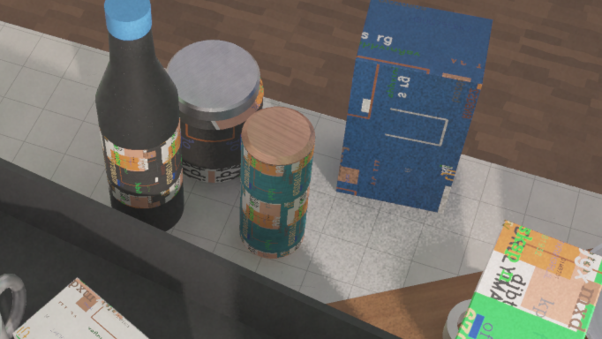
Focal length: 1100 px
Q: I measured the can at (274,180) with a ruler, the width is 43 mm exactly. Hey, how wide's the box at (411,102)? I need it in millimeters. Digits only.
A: 76
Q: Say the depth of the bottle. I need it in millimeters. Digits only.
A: 652
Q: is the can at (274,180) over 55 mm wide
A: No.
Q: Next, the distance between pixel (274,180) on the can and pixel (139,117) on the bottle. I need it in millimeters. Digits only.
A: 89
